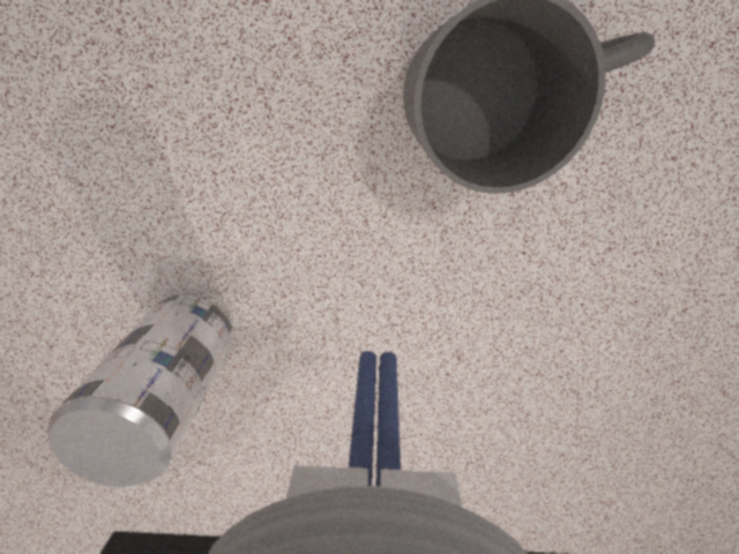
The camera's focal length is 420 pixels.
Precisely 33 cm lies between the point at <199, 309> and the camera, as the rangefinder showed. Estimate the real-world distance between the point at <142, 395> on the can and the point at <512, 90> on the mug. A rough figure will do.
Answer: ~30 cm
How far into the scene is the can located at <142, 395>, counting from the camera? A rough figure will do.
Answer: ~24 cm
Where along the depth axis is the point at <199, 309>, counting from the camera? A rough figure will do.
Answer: 33 cm
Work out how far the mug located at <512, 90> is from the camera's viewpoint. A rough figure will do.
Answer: ~27 cm
